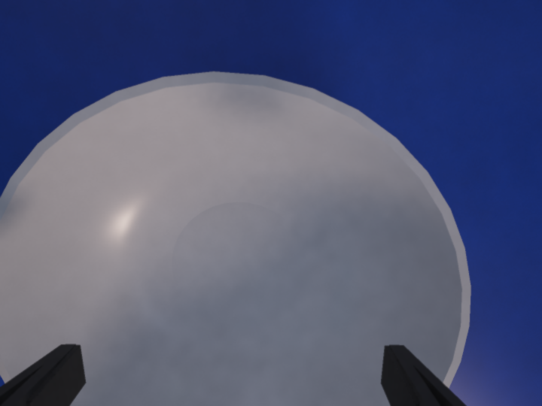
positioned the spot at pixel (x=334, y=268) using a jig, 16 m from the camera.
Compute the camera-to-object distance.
That 16 m doesn't fit this picture. I'd estimate 16.2 centimetres.
